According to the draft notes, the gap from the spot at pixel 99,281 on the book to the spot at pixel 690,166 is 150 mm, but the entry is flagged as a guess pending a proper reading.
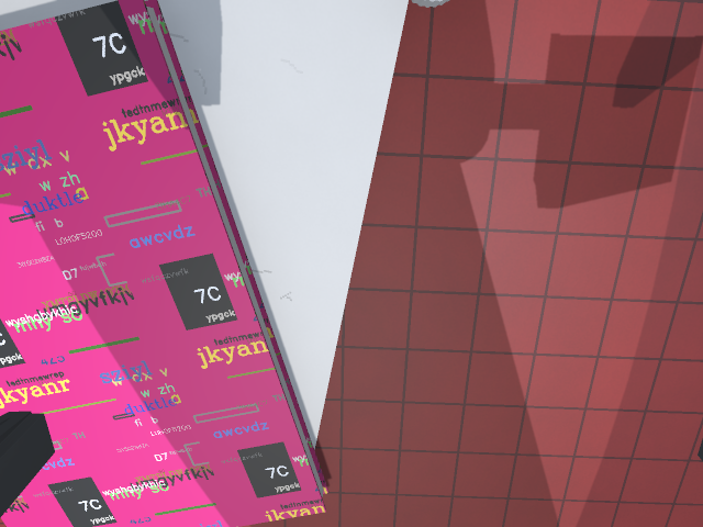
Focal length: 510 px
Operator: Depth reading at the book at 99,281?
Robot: 160 mm.
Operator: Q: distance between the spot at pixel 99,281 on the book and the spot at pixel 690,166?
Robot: 183 mm.
